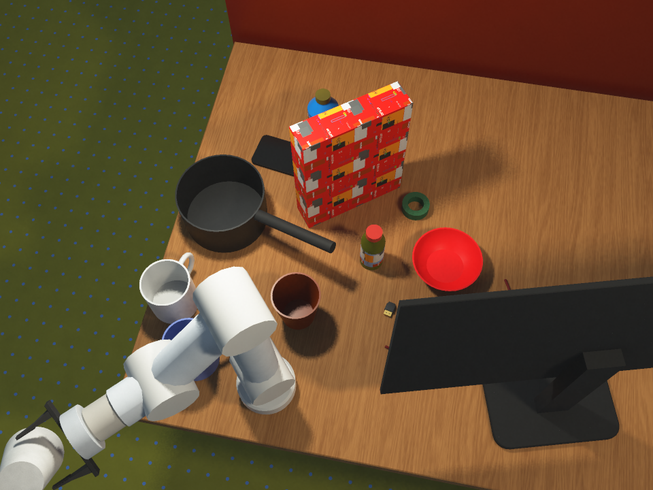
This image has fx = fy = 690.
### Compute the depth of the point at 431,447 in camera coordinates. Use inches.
~47 in

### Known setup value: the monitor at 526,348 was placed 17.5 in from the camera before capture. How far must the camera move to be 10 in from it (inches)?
7.5 in

